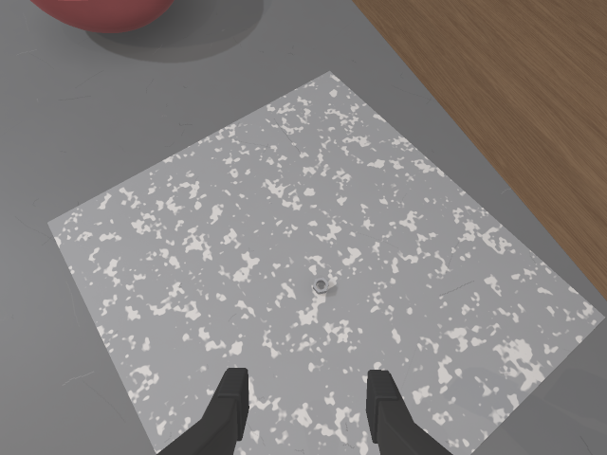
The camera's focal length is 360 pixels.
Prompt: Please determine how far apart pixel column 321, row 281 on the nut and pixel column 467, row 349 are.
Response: ~101 mm

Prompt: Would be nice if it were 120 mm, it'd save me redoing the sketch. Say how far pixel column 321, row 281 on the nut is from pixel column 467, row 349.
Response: Somewhere around 101 mm.

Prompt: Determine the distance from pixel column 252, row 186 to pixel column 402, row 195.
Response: Around 117 mm.

